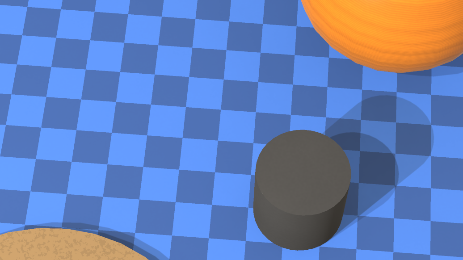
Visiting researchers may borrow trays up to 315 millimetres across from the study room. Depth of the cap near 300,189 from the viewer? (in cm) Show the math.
Actual size: about 2.6 cm
Endpoints: (255, 184), (346, 195)
Size in pixels = sqrt((346 - 255)^2 + (195 - 184)^2) = 92 px
Focal length: about 1210 px
Depth = focal length * actual size / size in pixels = 1210 * 2.6 / 92 = 34.2 cm
